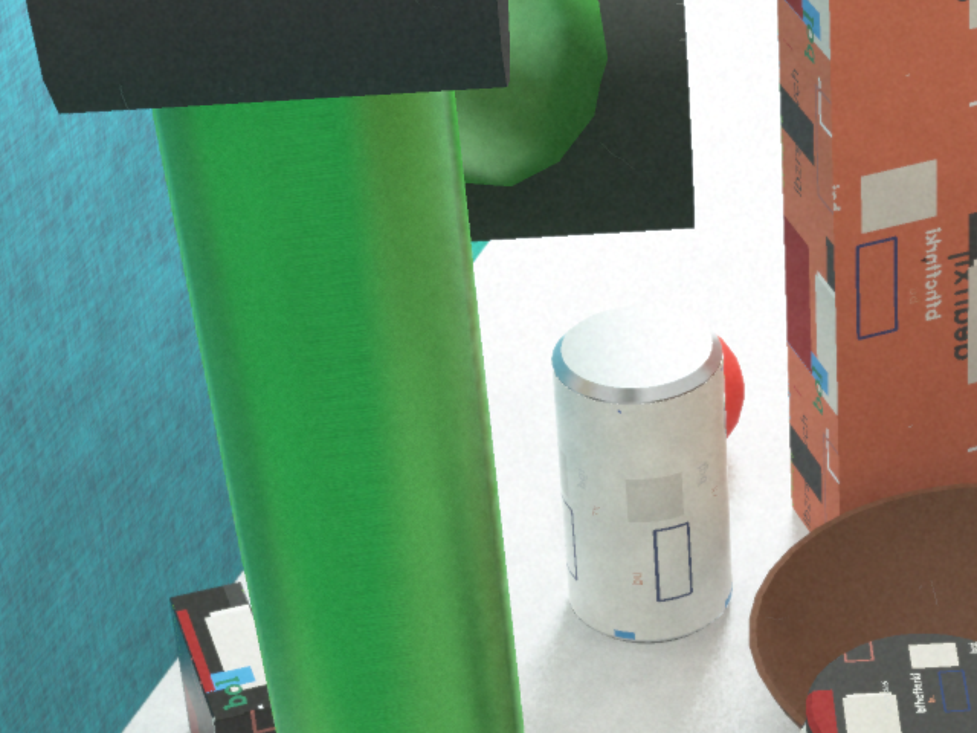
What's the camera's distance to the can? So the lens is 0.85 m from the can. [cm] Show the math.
Distance from the camera ≈ 85.0 cm (your figure)
No estimate is needed, so the answer is 85.0 cm.
